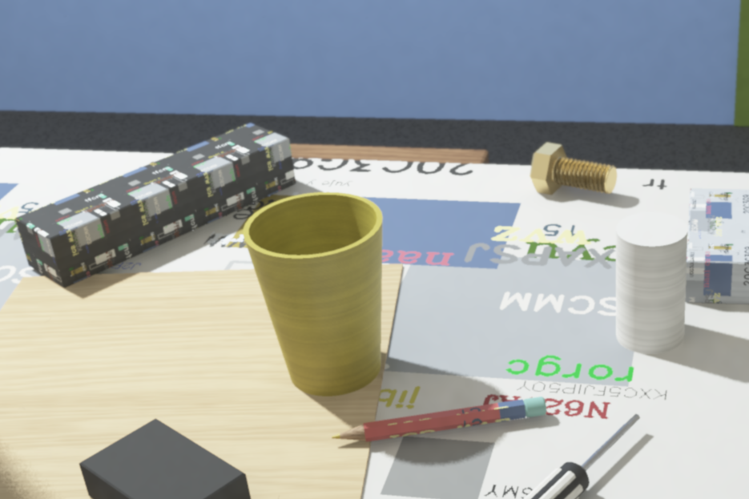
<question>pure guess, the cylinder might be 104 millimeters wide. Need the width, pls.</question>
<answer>38 millimeters</answer>
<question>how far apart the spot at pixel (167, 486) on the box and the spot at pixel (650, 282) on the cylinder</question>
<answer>274 millimeters</answer>
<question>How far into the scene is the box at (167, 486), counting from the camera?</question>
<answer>577 millimeters</answer>
